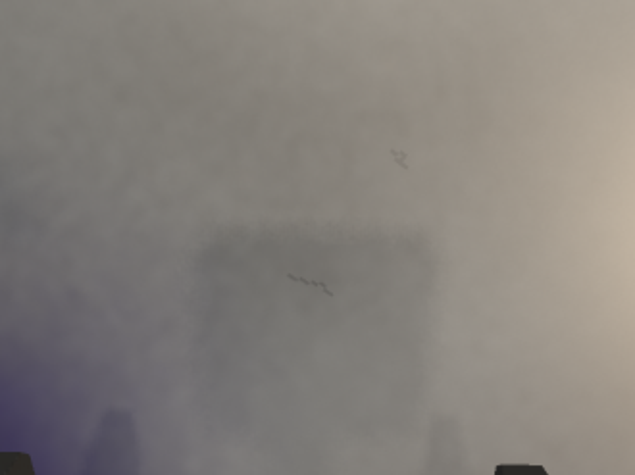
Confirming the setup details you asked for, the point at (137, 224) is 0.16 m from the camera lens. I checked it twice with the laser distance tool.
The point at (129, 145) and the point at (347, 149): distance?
~0.053 m.
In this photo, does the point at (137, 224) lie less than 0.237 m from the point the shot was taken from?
Yes.
